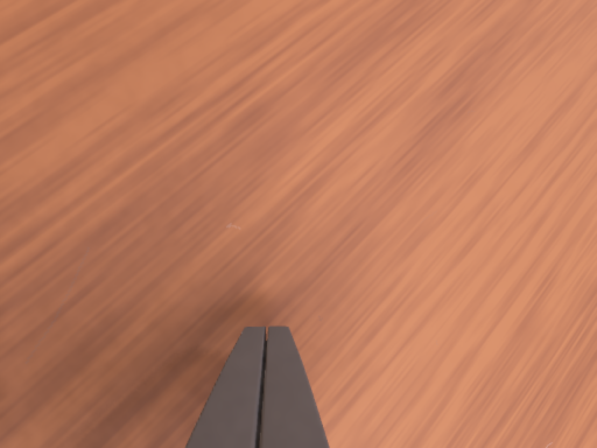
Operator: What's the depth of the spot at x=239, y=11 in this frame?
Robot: 5.8 in
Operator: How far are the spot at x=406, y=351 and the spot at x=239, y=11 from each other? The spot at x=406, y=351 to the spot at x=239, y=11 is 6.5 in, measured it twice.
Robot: 6.5 in
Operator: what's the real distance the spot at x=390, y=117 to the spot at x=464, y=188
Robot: 2.1 in
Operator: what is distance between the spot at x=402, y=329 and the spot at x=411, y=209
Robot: 2.2 in
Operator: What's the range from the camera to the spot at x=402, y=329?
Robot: 6.4 in
